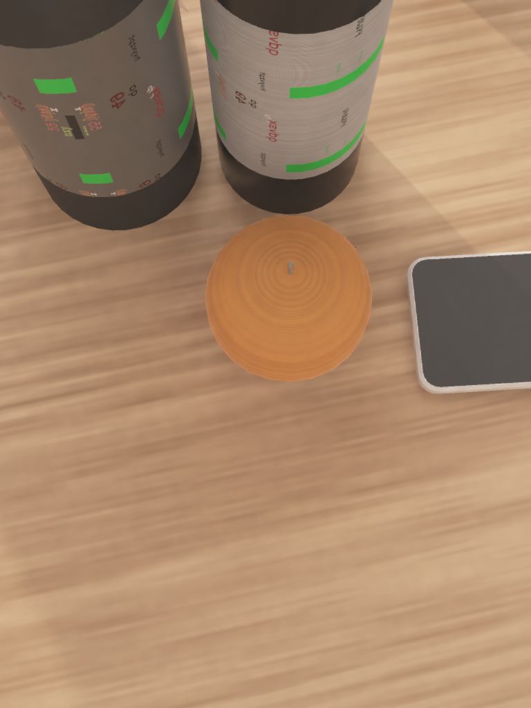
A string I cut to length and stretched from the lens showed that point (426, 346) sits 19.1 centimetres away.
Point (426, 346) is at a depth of 19.1 centimetres.
